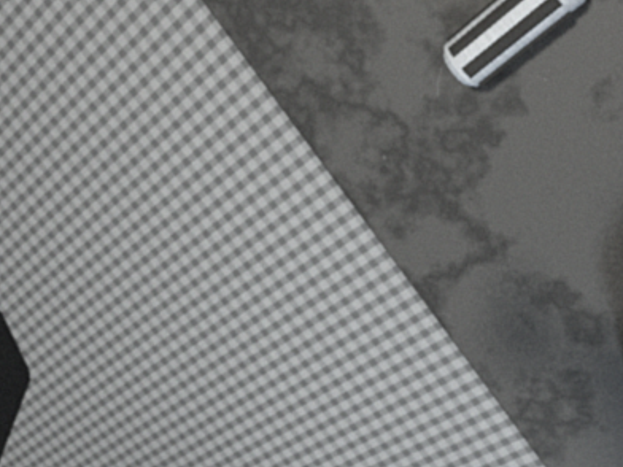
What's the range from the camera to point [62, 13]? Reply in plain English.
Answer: The camera is 126.3 centimetres from point [62, 13].
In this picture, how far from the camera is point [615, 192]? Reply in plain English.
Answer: 32.9 centimetres, roughly.
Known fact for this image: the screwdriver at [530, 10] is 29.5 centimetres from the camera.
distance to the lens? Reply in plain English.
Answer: The camera is 29.5 centimetres from the screwdriver at [530, 10].
